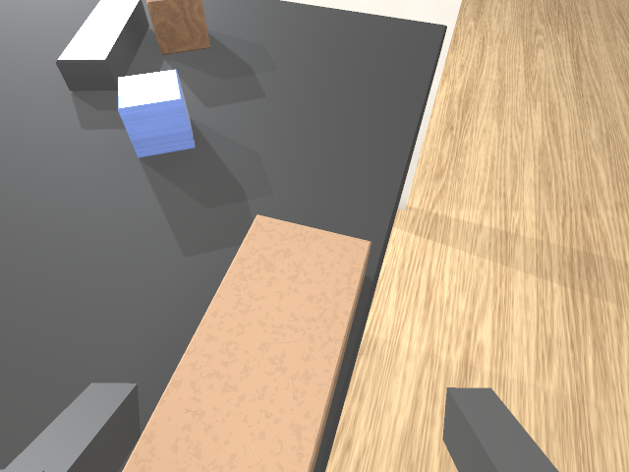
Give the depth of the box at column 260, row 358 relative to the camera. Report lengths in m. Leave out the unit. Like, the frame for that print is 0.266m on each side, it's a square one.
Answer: 0.151
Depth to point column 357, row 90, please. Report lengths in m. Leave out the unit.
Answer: 0.318
